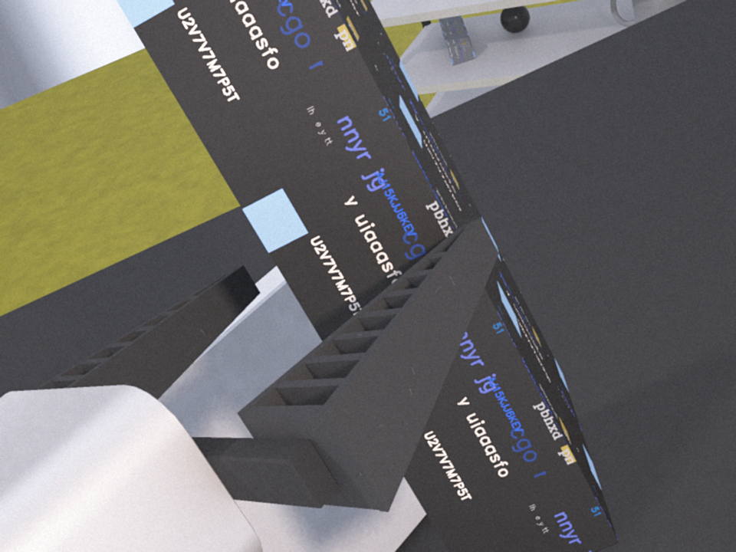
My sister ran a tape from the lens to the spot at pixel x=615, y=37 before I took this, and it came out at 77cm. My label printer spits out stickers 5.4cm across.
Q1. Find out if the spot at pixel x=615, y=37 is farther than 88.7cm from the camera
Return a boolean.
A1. False

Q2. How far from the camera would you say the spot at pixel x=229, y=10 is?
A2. 16.3cm

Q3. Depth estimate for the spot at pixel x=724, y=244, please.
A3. 51.1cm

